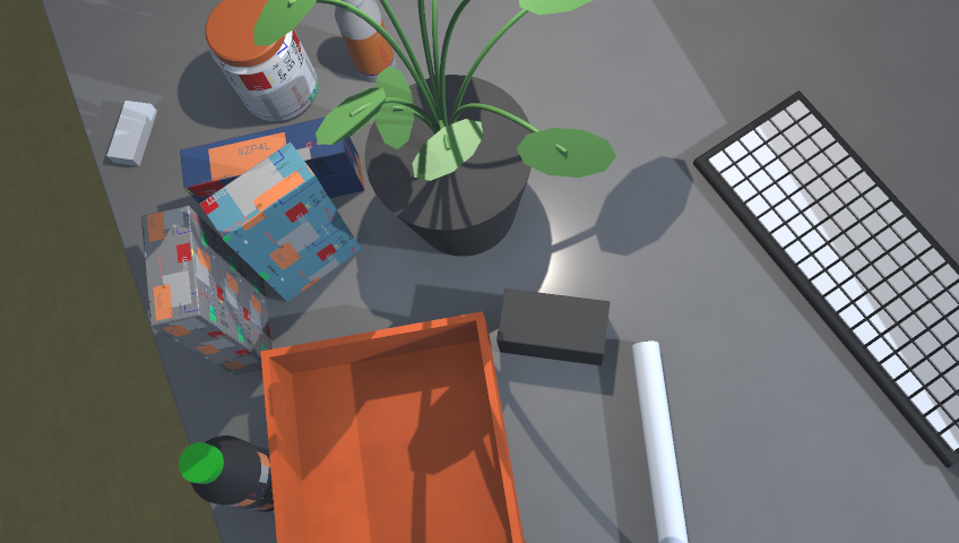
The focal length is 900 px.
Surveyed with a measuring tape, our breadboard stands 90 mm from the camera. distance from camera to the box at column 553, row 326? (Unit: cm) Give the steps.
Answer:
True size ≈ 9.5 cm
Edges: (500, 320), (605, 333)
Apparent size = √((605 - 500)² + (333 - 320)²) = 106 px
Distance from the camera = focal length × true size / apparent size = 900 × 9.5 / 106 = 80.7 cm
